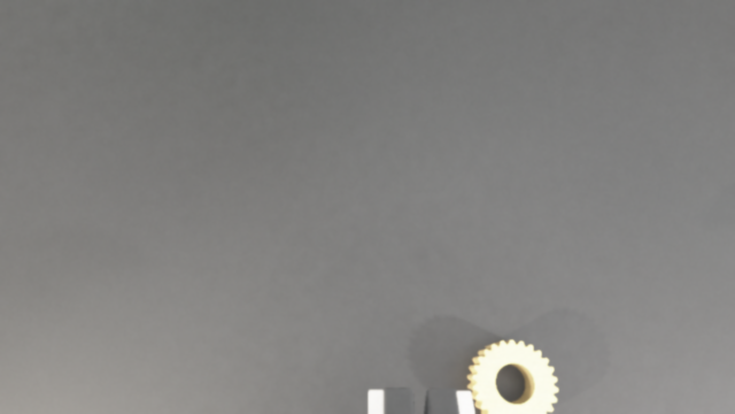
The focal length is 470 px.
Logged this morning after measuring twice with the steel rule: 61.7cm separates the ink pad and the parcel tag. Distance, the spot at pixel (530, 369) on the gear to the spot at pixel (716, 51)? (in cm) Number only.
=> 16.3
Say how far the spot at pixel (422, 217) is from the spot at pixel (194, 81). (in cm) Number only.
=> 12.1
